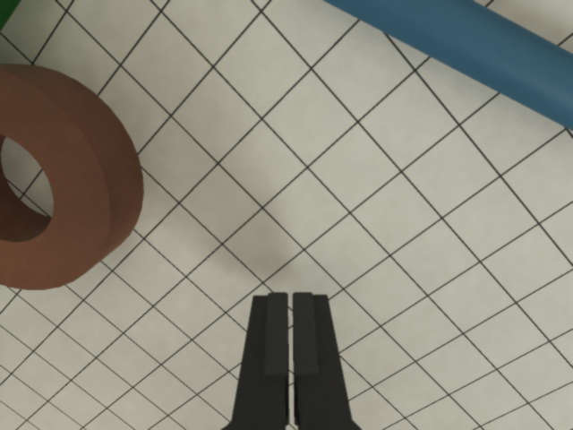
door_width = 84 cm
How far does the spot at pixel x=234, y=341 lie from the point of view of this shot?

13 cm

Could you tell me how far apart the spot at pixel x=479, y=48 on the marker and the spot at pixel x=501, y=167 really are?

4 cm

